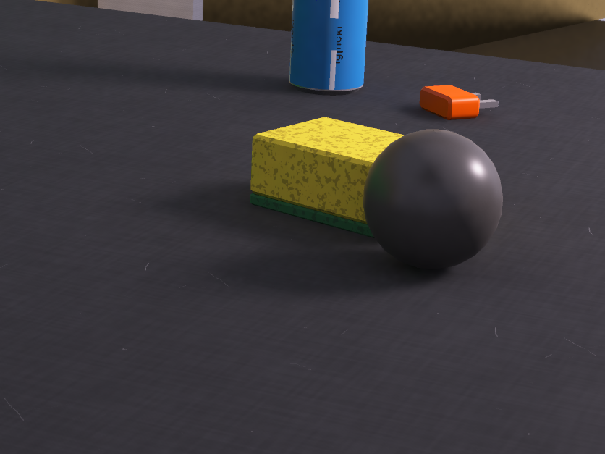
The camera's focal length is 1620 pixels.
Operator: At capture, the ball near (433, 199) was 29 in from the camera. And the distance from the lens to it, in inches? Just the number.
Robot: 29
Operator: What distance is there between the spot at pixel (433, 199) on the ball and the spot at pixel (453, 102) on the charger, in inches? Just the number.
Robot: 13
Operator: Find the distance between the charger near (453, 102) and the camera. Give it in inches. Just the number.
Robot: 42
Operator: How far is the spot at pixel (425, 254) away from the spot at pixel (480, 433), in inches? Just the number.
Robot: 7
